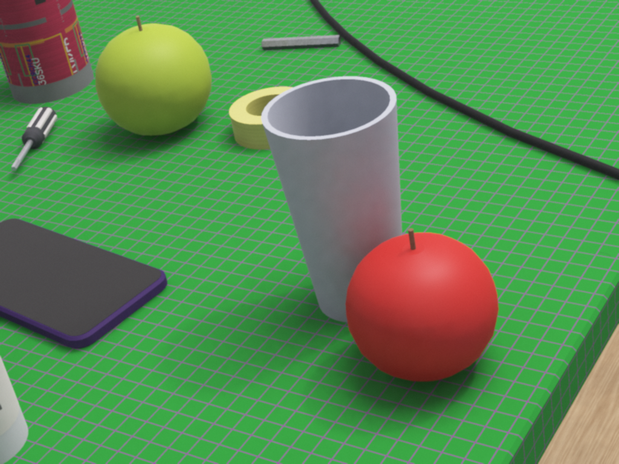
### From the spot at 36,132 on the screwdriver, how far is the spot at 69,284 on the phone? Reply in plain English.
The segment joining the spot at 36,132 on the screwdriver and the spot at 69,284 on the phone has a length of 206 mm.

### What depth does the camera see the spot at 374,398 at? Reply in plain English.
Seen from the camera, the spot at 374,398 lies at a depth of 543 mm.

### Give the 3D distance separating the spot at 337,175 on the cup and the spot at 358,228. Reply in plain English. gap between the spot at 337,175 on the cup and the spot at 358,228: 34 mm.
In the real scene, the spot at 337,175 on the cup and the spot at 358,228 are separated by 34 mm, point to point.

